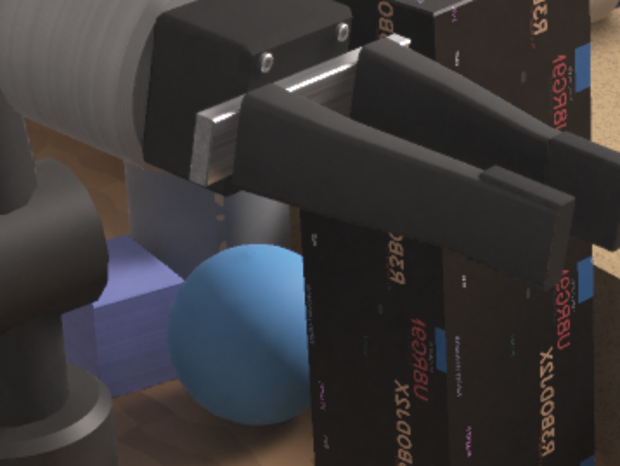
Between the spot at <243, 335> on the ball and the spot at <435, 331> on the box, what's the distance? 0.134m.
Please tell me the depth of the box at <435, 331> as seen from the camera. 0.903m.
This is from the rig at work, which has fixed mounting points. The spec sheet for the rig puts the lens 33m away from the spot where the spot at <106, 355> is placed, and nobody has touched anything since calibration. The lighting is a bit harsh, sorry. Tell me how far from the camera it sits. It looks closer to 1.076m, so I'd double-check that 33m.
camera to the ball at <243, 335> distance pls 1.021m.
